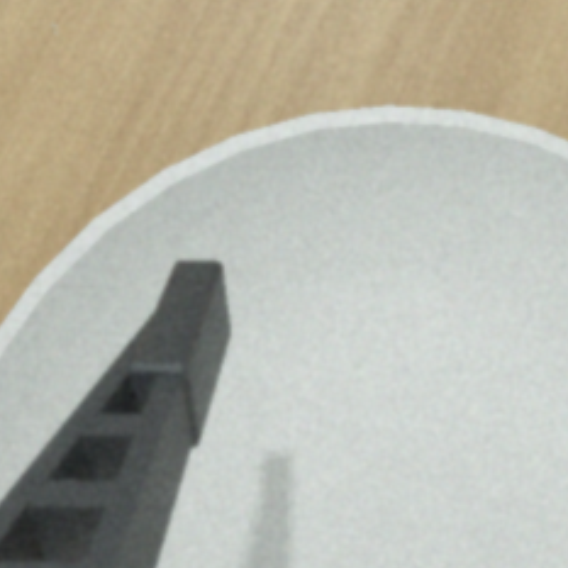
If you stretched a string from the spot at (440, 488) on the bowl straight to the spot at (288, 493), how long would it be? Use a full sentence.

The vector from the spot at (440, 488) on the bowl to the spot at (288, 493) has a length of 0.032 meters.

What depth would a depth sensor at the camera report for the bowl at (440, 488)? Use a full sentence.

The distance from the camera to the bowl at (440, 488) is 0.178 meters.

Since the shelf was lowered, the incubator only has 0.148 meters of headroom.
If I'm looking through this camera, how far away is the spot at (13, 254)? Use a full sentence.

In camera coordinates, the spot at (13, 254) has a depth of 0.188 meters.

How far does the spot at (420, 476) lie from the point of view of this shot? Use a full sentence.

The distance from the camera to the spot at (420, 476) is 0.178 meters.

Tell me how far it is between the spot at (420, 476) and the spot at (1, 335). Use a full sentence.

The direct distance between the spot at (420, 476) and the spot at (1, 335) works out to 0.088 meters.

